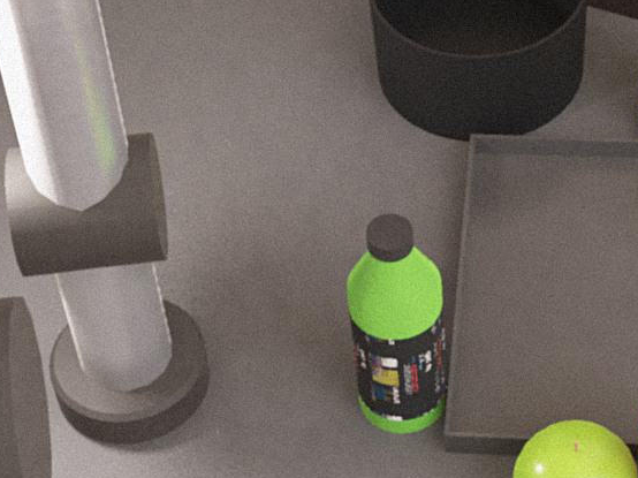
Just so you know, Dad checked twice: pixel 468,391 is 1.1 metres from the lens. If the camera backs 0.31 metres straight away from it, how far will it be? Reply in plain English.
That would be 1.41 metres.
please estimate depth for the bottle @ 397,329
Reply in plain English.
1.02 metres.
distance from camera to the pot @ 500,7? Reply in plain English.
The camera is 1.28 metres from the pot @ 500,7.
